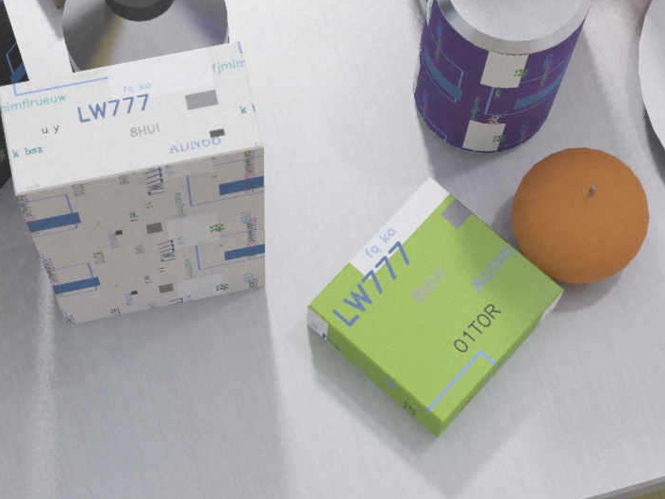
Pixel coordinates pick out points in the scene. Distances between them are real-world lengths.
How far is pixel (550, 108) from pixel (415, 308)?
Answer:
As the crow flies, pixel (550, 108) to pixel (415, 308) is 12 centimetres.
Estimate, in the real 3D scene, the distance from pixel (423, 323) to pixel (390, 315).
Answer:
Going straight from pixel (423, 323) to pixel (390, 315) covers 1.5 centimetres.
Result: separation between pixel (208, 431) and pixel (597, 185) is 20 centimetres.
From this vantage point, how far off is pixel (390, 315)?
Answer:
The range from the camera to pixel (390, 315) is 78.8 centimetres.
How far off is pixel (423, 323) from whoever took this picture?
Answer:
The depth at pixel (423, 323) is 78.8 centimetres.
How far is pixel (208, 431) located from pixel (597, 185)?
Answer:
The vector from pixel (208, 431) to pixel (597, 185) has a length of 20 centimetres.
